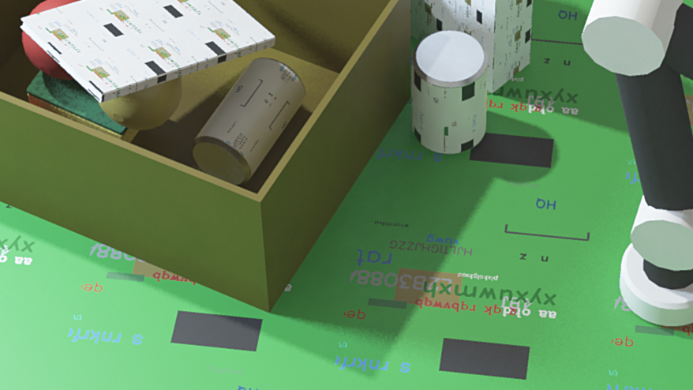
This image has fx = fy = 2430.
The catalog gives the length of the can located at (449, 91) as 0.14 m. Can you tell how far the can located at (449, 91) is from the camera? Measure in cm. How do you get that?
Real span ≈ 14.0 cm (your figure)
Endpoints: (449, 31), (449, 153)
Span in the image = 153 − 31 = 122 px
Depth = focal length × real span / span in the image = 2430 × 14.0 / 122 = 278.9 cm
